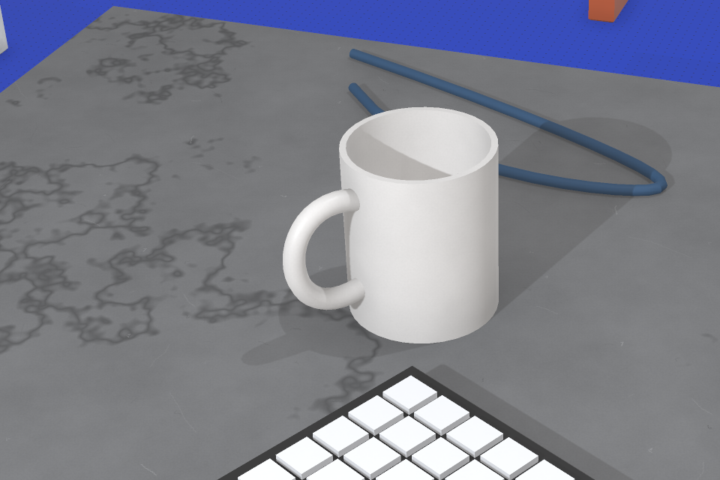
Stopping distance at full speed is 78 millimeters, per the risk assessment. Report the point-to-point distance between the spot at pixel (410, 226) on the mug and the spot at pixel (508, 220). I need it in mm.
around 129 millimeters
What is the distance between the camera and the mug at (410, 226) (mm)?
around 668 millimeters
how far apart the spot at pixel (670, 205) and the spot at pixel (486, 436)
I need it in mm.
around 225 millimeters
